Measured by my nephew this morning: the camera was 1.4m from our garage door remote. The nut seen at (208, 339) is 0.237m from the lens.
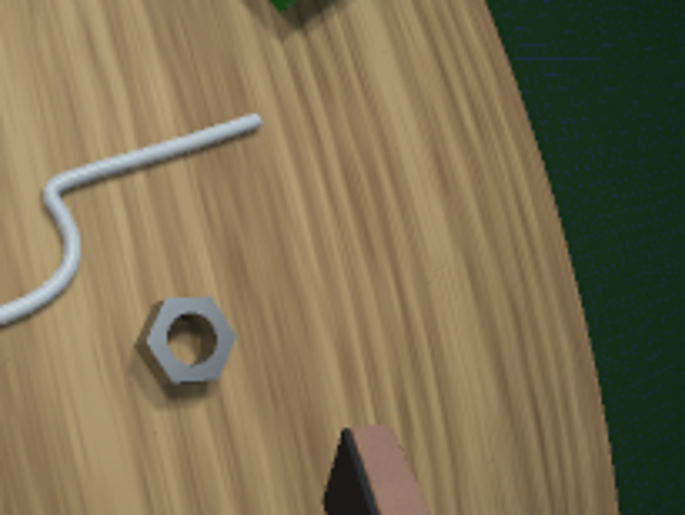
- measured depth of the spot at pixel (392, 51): 0.314m
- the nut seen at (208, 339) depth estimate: 0.237m
